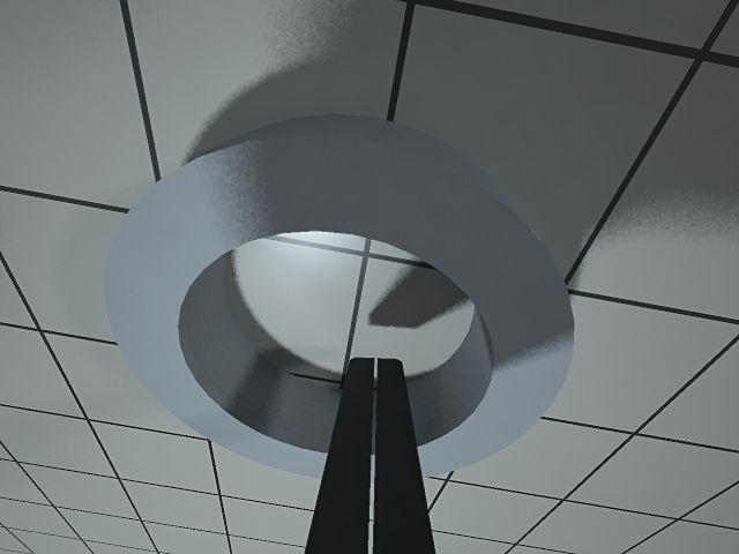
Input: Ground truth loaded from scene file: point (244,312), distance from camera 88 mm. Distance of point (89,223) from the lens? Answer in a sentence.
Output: Measured from the camera, point (89,223) is 77 mm away.
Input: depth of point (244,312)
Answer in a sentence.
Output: The distance from the camera to point (244,312) is 88 mm.
